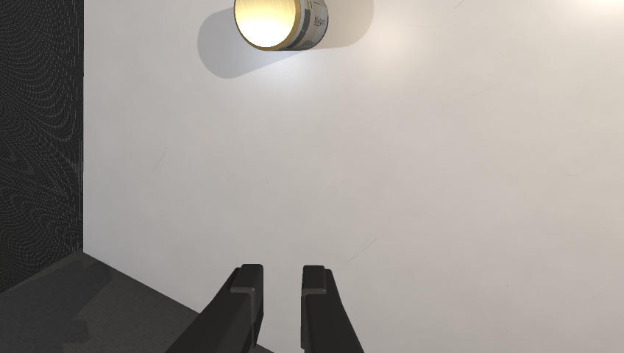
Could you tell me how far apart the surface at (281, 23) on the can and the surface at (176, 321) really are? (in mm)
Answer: 582
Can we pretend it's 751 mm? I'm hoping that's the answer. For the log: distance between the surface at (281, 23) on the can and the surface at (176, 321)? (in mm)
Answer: 582
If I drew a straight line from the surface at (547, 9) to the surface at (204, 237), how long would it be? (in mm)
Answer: 583
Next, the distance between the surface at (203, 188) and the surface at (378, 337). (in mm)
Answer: 383
